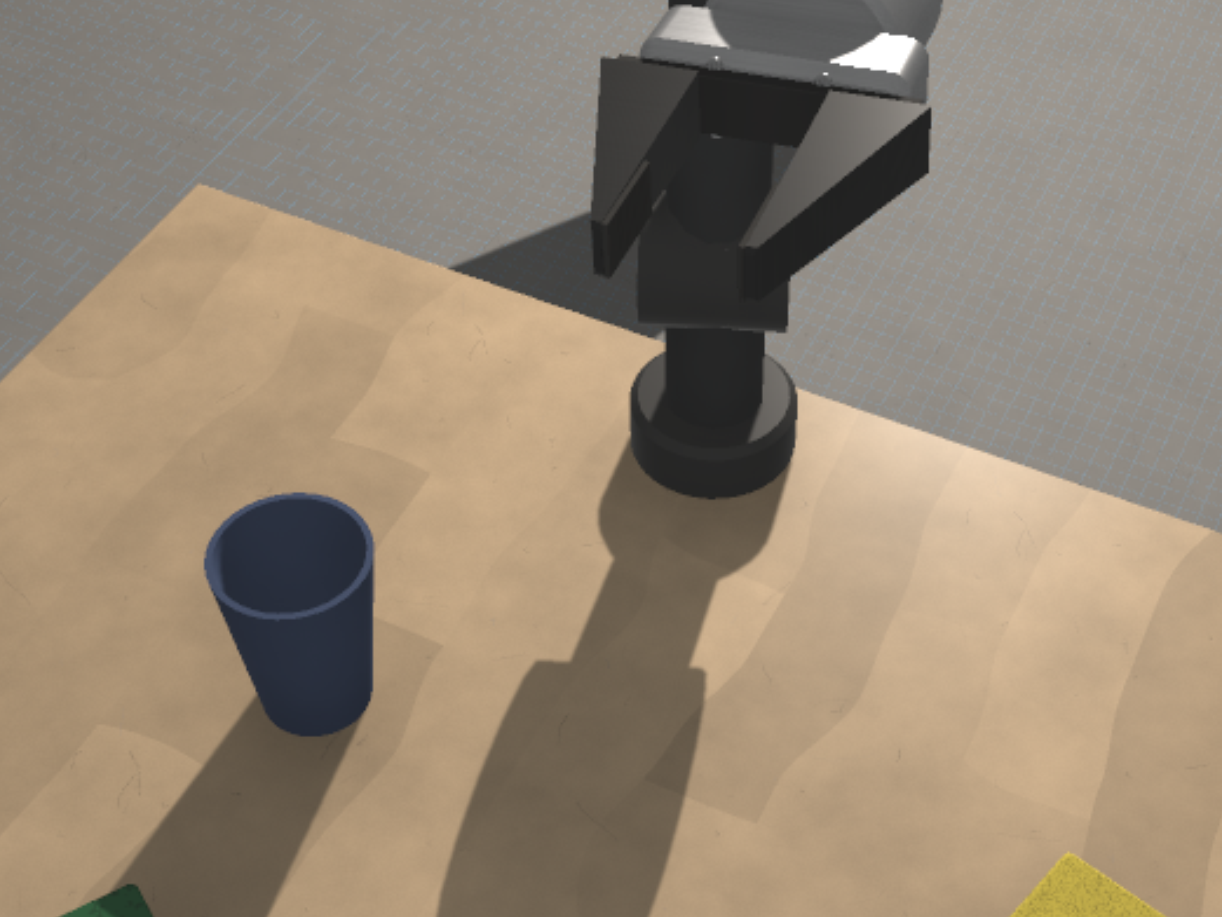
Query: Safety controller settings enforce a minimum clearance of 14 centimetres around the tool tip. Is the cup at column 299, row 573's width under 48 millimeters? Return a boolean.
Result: false
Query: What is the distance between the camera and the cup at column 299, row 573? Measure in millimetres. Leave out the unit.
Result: 921
